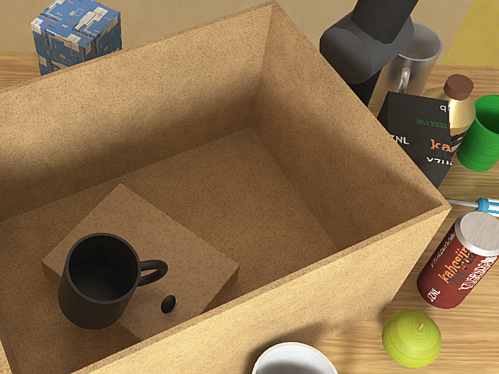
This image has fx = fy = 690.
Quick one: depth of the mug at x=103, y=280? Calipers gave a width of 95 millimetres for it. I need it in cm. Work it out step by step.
Actual size ≈ 9.5 cm (your figure)
Endpoints: (63, 313), (132, 247)
Size in pixels = sqrt((132 - 63)^2 + (313 - 247)^2) = 95 px
Distance from the camera = focal length * actual size / size in pixels = 690 * 9.5 / 95 = 69.0 cm
